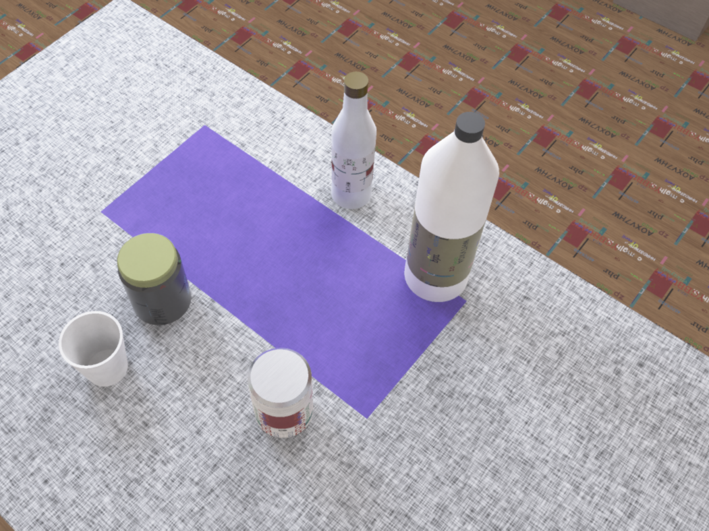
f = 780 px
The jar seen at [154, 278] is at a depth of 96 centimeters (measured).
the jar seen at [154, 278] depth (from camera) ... 96 centimeters.
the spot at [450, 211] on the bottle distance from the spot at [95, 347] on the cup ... 49 centimeters.
